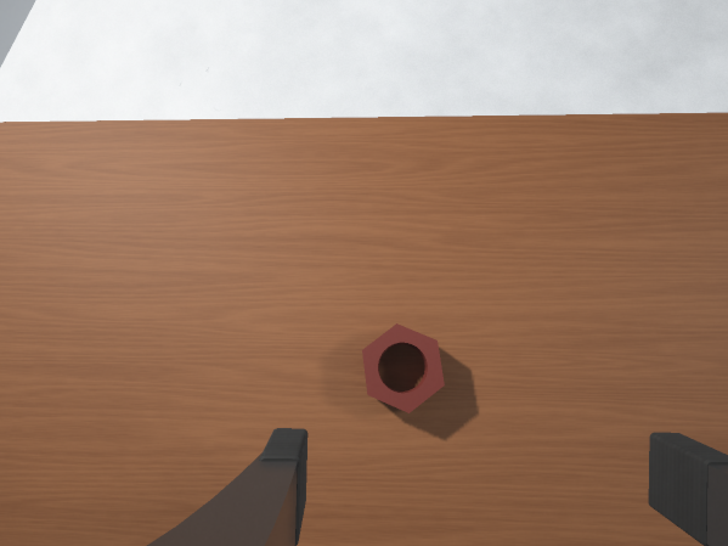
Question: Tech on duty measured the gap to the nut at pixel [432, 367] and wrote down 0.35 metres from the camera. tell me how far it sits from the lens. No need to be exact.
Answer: 0.35 metres

